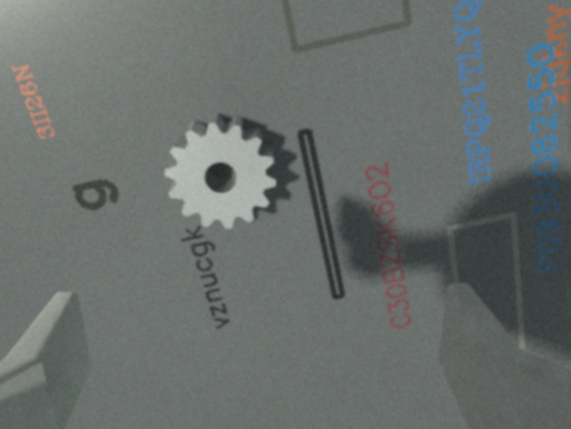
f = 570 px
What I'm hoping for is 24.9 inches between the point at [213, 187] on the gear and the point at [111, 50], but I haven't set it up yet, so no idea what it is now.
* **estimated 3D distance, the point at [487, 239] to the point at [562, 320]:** 2.3 inches
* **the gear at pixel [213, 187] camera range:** 8.8 inches
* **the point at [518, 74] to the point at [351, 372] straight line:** 6 inches
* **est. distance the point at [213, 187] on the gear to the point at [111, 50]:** 2.5 inches
